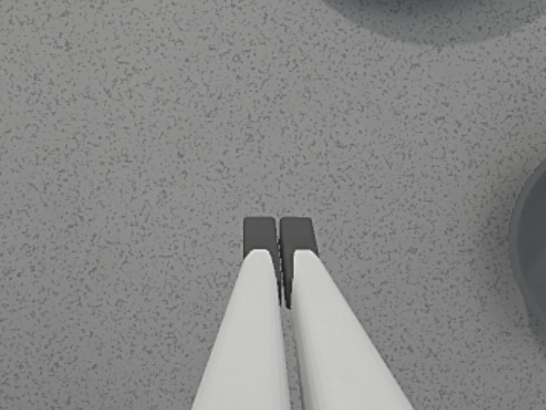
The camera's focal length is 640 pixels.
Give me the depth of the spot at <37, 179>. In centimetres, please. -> The z-distance from the camera to the spot at <37, 179> is 26.8 centimeters.
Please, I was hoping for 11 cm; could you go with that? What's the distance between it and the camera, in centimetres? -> The spot at <37, 179> sits 26.8 centimeters from the camera.
